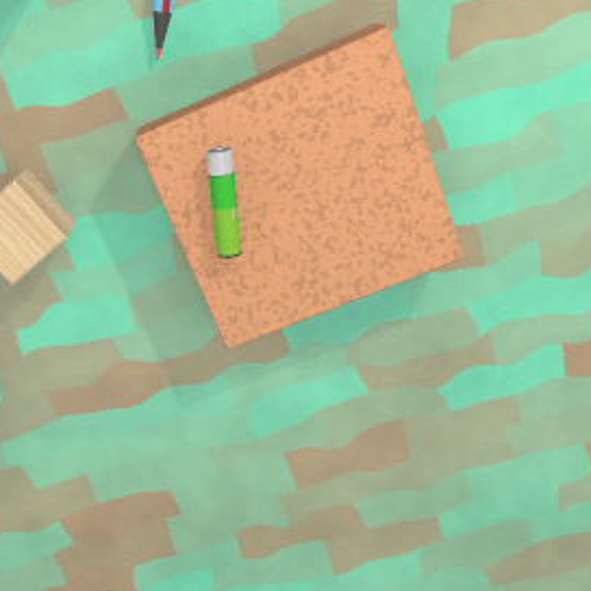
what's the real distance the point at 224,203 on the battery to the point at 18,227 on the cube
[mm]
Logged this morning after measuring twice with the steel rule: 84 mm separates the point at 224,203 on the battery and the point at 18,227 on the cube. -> 84 mm
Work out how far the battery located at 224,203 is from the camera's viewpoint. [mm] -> Roughly 368 mm
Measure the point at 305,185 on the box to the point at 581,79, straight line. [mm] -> Roughly 122 mm
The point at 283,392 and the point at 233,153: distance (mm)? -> Roughly 121 mm
